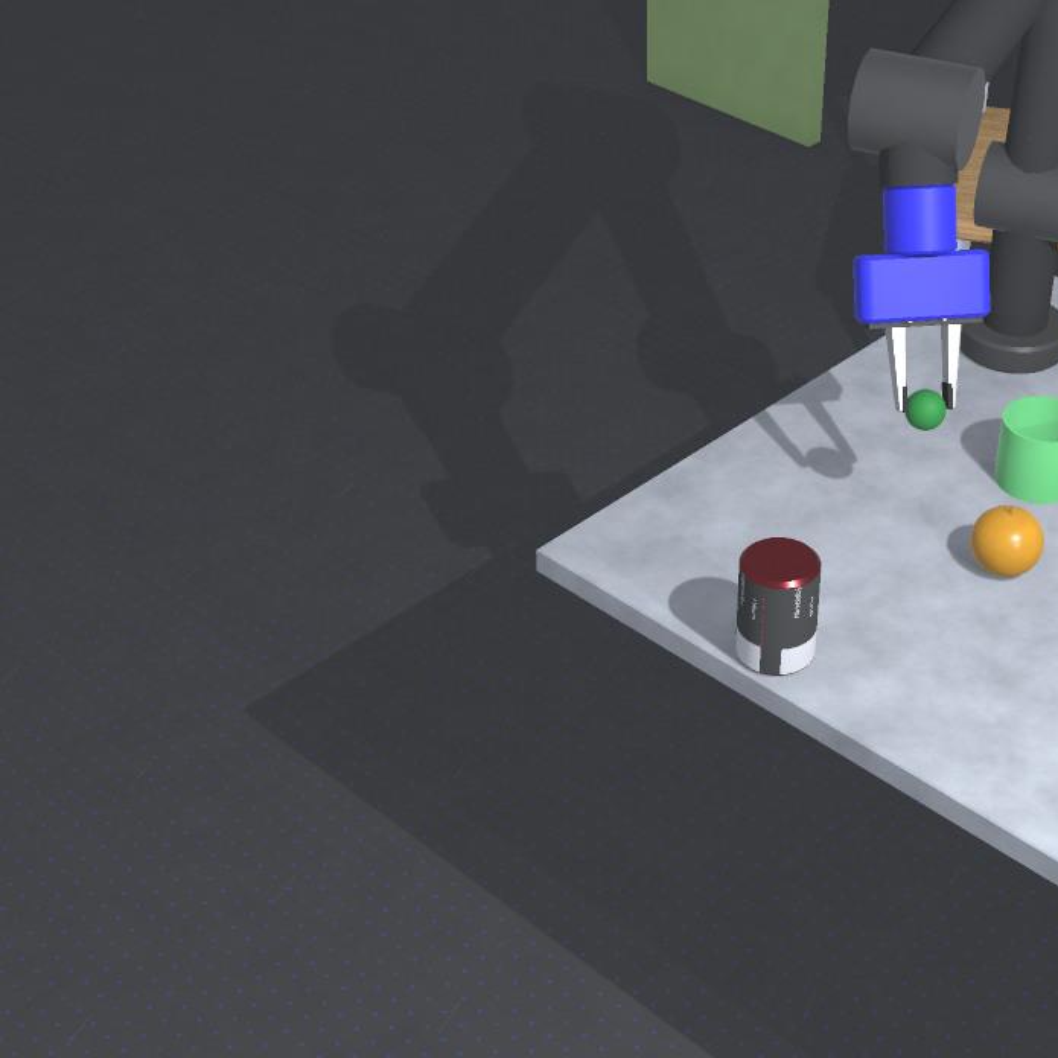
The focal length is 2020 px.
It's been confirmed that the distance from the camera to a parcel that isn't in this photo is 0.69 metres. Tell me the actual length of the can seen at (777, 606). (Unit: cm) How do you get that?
Distance: about 183.5 cm
Opposite edges: (775, 675), (781, 538)
Span in the image = sqrt((781 - 775)^2 + (675 - 538)^2) = 137 px
Physical span = distance * span in the image / focal length = 183.5 * 137 / 2020 = 12.4 cm
